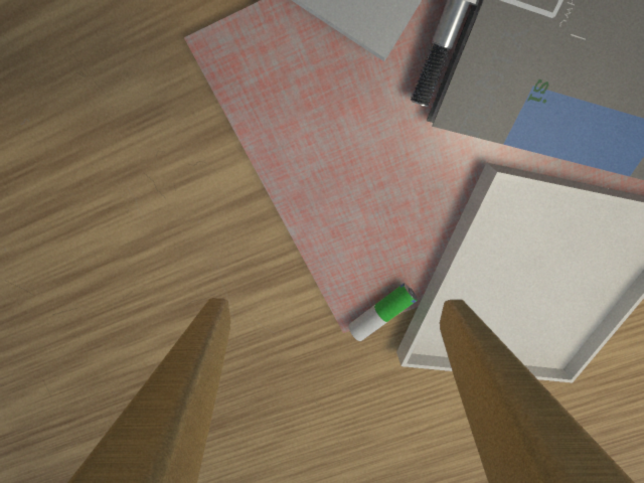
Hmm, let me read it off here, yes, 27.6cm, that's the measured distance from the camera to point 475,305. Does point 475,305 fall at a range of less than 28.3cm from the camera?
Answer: yes
